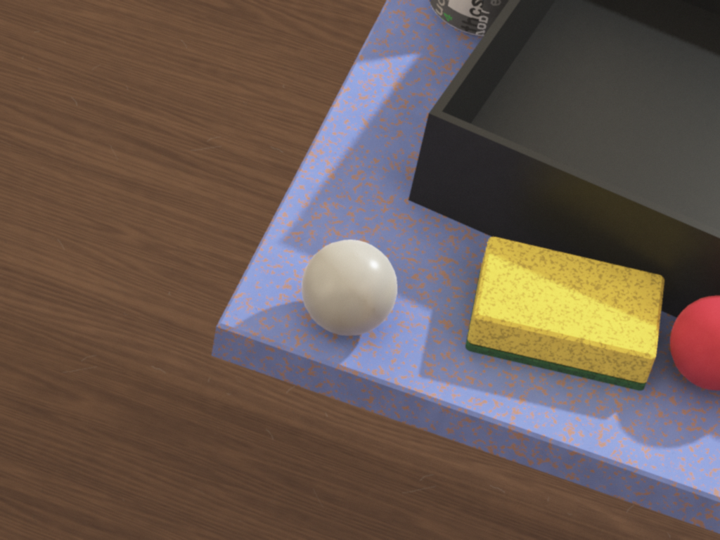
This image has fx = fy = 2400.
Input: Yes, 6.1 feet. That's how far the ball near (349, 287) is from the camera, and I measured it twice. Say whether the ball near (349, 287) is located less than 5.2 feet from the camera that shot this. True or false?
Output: false
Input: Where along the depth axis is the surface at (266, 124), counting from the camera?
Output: The camera is 11.9 feet from the surface at (266, 124).
